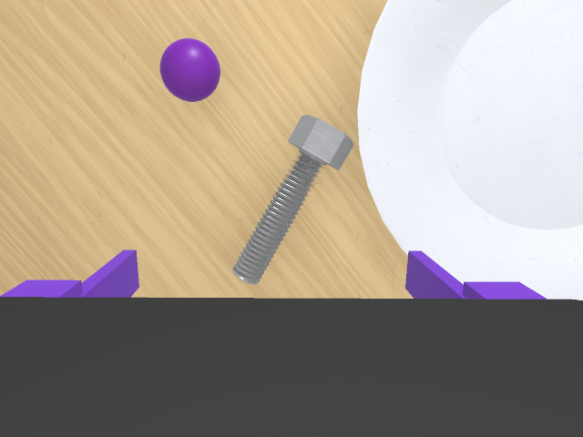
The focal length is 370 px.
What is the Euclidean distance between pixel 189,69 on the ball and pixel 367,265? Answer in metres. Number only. 0.166
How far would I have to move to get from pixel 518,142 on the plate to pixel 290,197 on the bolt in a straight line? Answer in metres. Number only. 0.147
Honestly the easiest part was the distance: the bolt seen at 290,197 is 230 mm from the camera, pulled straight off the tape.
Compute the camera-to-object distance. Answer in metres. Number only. 0.23
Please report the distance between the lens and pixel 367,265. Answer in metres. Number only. 0.263
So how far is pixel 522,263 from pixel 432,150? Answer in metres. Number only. 0.094
